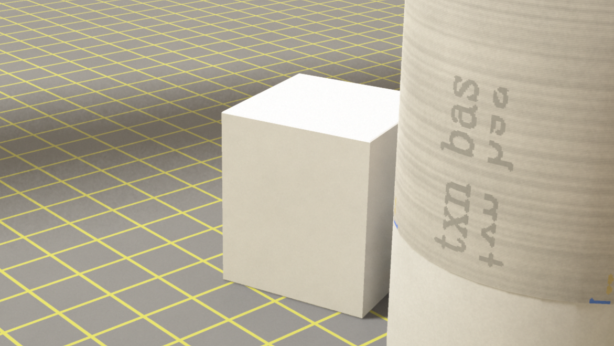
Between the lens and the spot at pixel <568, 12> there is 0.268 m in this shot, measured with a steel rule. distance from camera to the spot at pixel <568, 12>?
0.268 m

